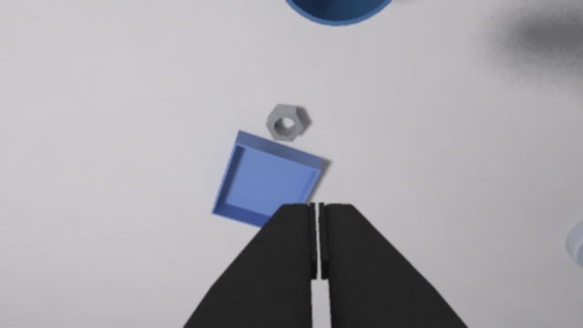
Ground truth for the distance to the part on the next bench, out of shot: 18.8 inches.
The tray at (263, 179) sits 17.1 inches from the camera.
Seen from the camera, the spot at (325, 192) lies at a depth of 17.5 inches.
